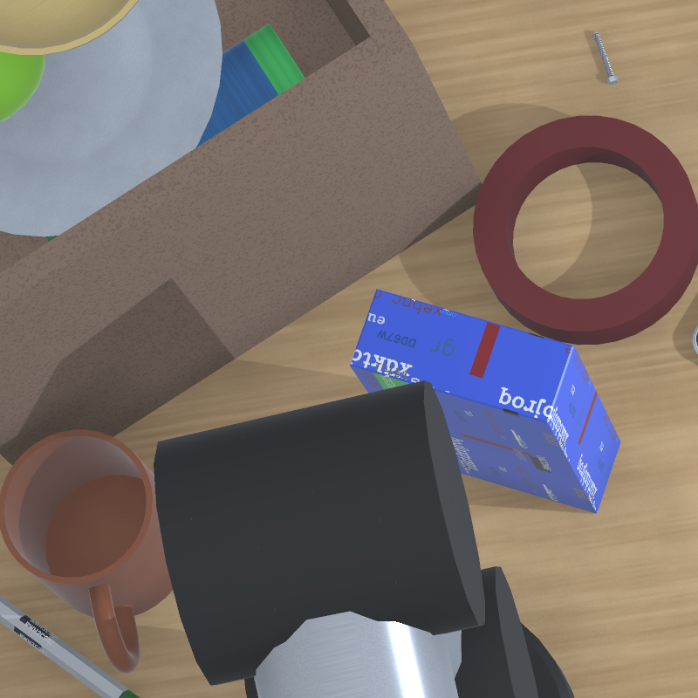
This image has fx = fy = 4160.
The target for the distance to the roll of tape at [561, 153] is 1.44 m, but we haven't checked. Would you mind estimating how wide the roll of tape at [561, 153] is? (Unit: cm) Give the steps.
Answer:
Depth ~ 198.0 cm
Opposite edges: (482, 268), (693, 192)
Apparent span = sqrt((693 - 482)**2 + (268 - 192)**2) = 224 px
True span = depth * apparent span / focal length = 198.0 * 224 / 4160 = 10.7 cm
